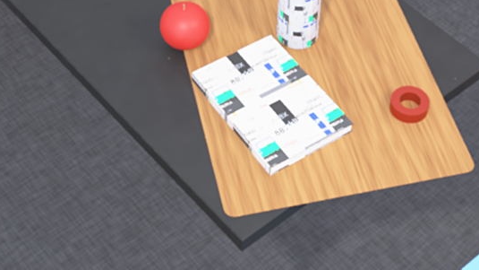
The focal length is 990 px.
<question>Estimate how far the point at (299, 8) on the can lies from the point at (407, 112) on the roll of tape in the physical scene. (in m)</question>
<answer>0.23 m</answer>
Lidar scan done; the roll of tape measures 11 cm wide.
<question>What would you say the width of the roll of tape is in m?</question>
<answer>0.11 m</answer>
